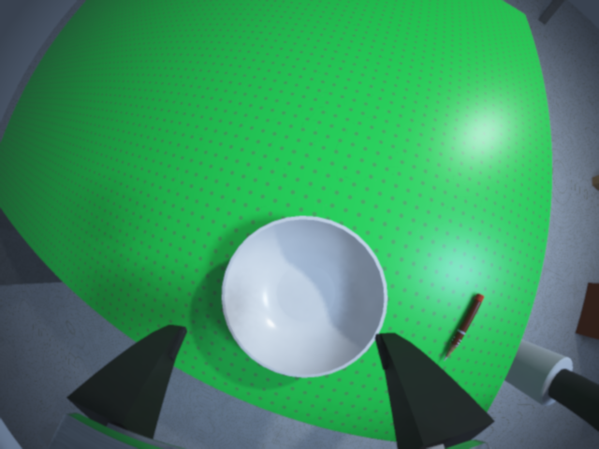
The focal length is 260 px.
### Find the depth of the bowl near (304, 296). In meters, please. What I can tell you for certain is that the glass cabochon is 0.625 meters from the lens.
roughly 0.276 meters

